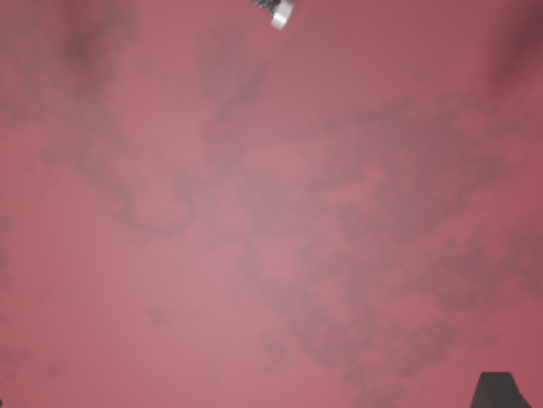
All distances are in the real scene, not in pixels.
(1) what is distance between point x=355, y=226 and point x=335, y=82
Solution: 1.8 in
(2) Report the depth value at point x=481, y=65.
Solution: 6.3 in
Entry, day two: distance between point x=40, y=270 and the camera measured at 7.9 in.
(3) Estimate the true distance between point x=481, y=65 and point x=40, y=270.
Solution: 6.2 in
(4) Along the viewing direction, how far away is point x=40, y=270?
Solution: 7.9 in
